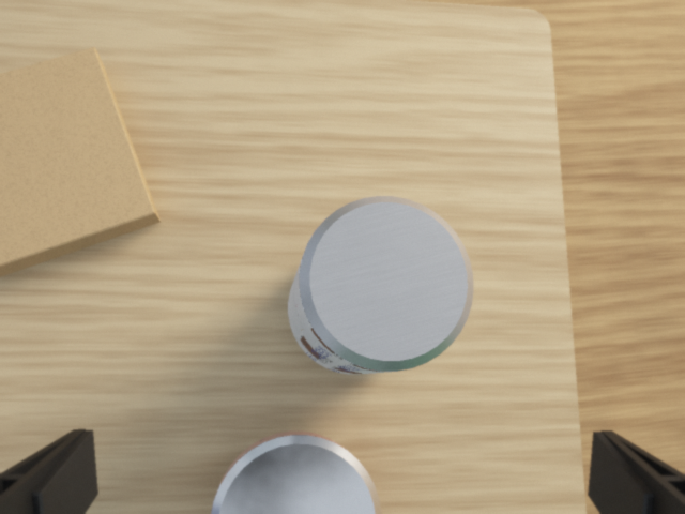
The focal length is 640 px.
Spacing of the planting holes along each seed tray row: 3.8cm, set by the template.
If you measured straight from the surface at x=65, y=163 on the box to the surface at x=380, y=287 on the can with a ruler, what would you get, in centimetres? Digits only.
19.4
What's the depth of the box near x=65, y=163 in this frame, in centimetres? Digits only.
34.5
